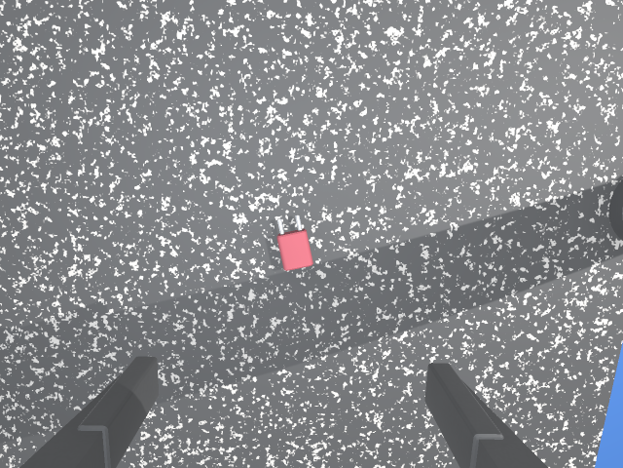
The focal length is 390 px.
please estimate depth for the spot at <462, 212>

Somewhere near 417 mm.

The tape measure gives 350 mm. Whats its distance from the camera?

That's 350 mm.

